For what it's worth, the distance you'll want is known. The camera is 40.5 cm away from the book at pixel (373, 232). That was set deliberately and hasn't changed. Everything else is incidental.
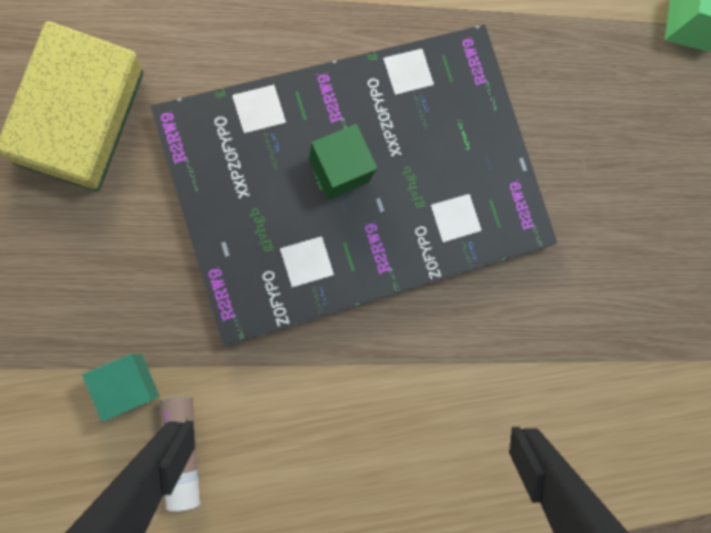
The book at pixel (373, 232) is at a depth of 40.5 cm.
